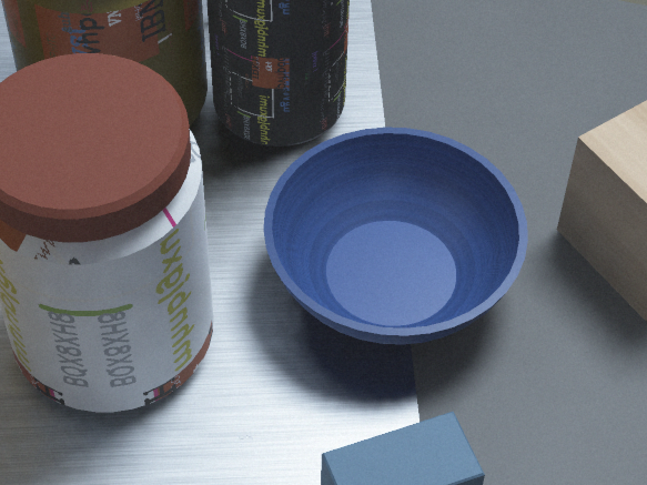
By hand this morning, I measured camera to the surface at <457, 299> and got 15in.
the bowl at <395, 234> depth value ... 15.6in
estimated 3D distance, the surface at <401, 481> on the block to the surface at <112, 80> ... 4.4in
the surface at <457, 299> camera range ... 15in
